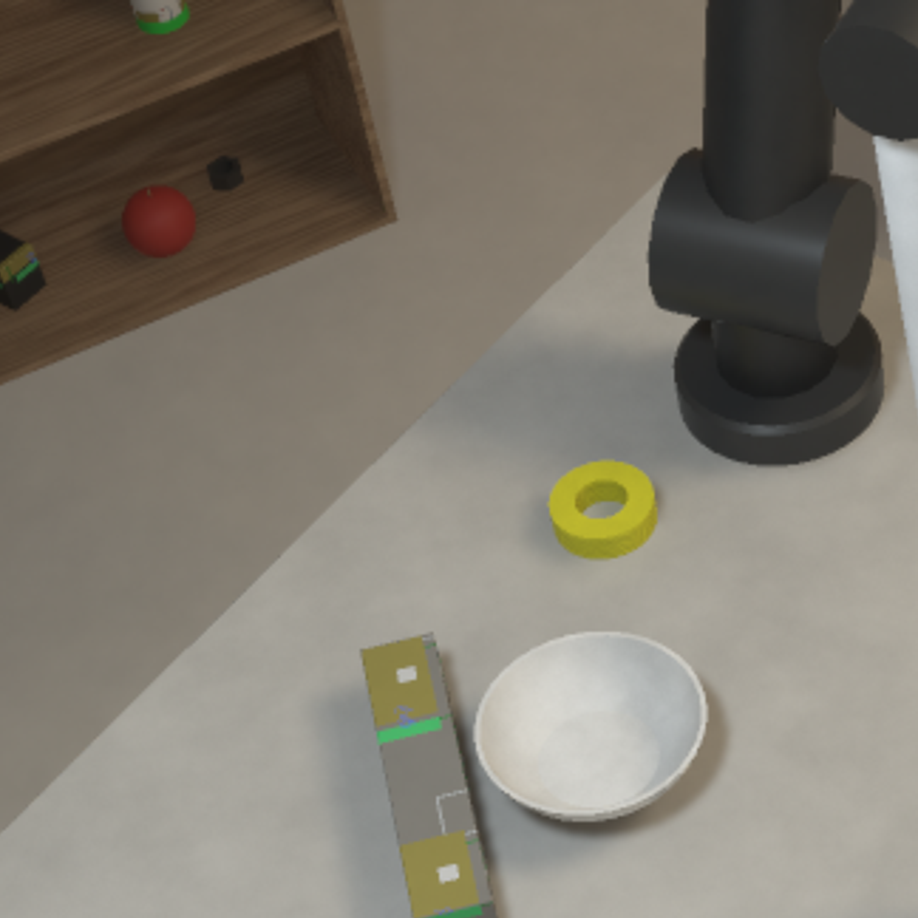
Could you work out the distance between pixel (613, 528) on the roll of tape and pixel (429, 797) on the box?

around 0.23 meters

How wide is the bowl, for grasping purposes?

around 0.12 meters

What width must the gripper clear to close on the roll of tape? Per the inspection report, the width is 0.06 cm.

About 0.06 meters, going by the photo. Is 0.06 cm a typo?

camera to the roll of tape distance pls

around 1.69 meters

